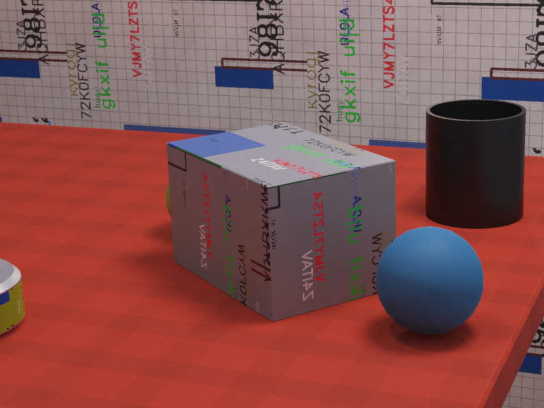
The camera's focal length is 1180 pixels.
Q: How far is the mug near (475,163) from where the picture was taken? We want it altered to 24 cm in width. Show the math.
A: Real size: about 7.7 cm
Opposite edges: (425, 164), (524, 164)
Apparent size = 524 - 425 = 99 px
Depth = focal length * real size / apparent size = 1180 * 7.7 / 99 = 91.8 cm
